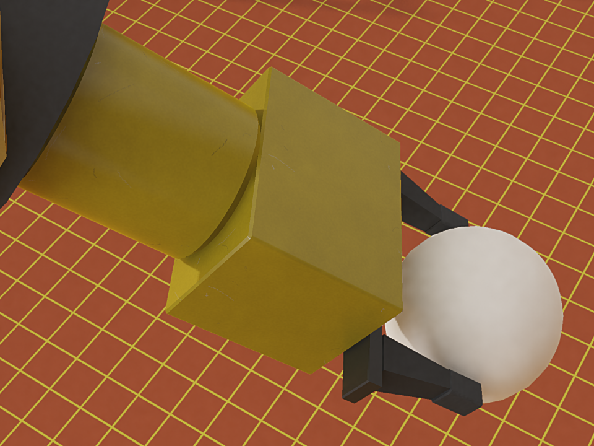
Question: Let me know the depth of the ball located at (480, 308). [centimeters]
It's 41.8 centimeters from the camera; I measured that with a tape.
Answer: It's 41.8 centimeters away.

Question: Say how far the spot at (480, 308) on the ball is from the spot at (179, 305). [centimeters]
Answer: 13.6 centimeters

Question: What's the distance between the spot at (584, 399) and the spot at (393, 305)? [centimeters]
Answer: It comes to 41.3 centimeters.

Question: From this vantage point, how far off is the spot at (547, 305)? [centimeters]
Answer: The depth is 42.9 centimeters.

